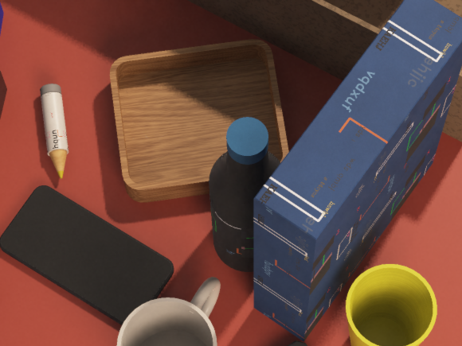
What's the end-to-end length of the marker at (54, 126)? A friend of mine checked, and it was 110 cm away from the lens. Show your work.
Depth = 110.0 cm, as given
Opposite edges: (49, 83), (61, 178)
Apparent size = √((61 - 49)² + (178 - 83)²) = 96 px
Focal length ≈ 1560 px
True size = depth · apparent size / focal length = 110.0 · 96 / 1560 = 6.8 cm
